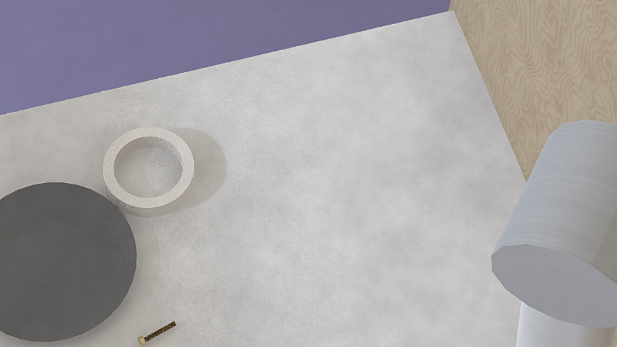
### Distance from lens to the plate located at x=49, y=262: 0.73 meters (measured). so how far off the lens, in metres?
You said it's 0.73 meters.

